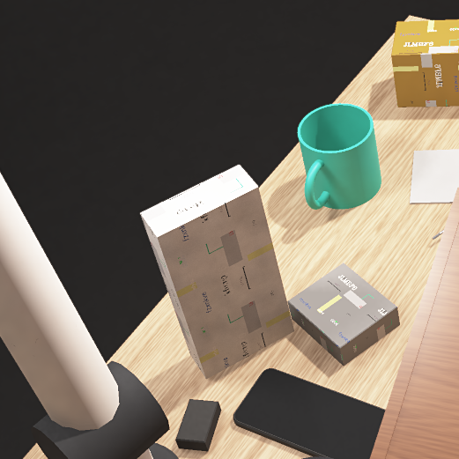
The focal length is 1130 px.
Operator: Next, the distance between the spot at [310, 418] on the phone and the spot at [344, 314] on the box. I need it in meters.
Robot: Roughly 0.113 m.
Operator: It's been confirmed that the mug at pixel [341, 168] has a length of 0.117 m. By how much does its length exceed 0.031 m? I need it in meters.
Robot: 0.086 m.
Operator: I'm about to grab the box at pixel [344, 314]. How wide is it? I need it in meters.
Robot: Roughly 0.079 m.
